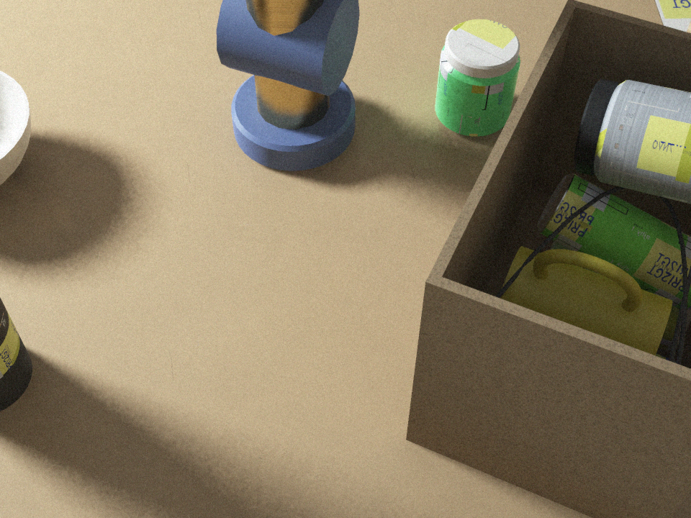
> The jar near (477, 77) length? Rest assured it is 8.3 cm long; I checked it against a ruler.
8.3 cm
